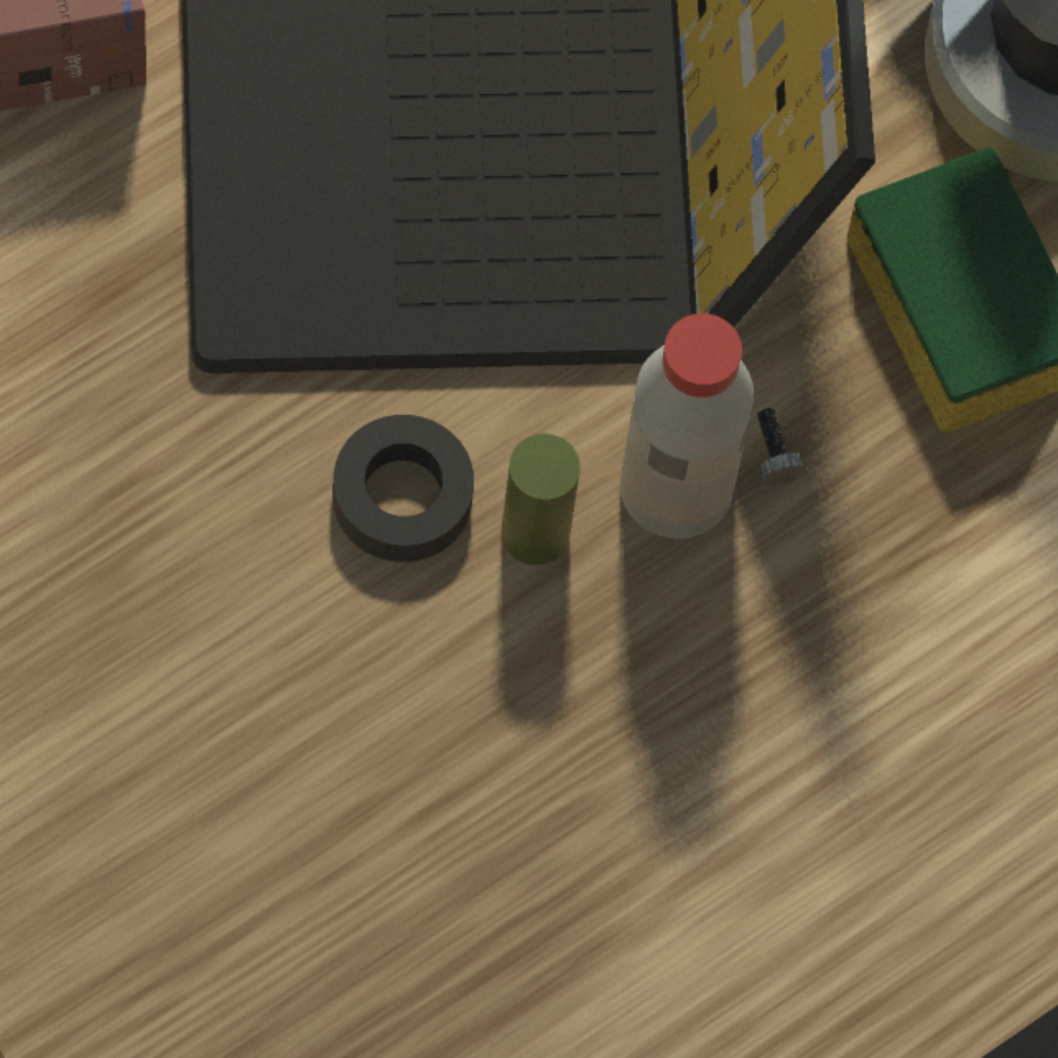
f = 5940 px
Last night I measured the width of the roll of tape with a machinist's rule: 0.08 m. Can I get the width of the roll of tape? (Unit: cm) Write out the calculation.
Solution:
Real size = 8.0 cm (given)
No estimate is needed, so the answer is 8.0 cm.
